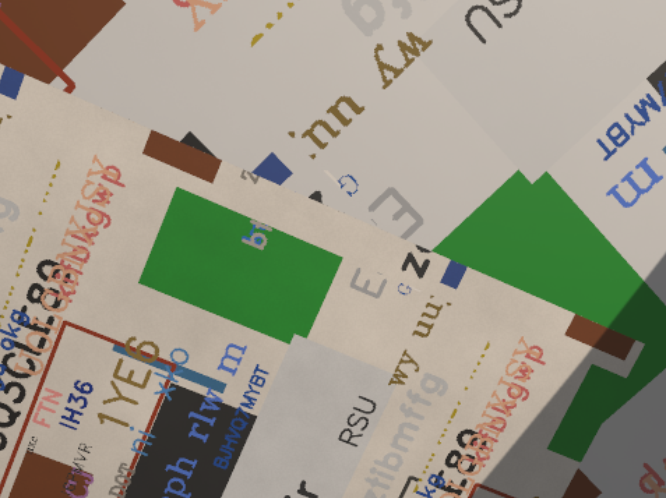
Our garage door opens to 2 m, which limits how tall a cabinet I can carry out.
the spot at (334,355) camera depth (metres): 0.273
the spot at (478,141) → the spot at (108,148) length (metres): 0.138
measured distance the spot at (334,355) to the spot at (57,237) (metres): 0.114
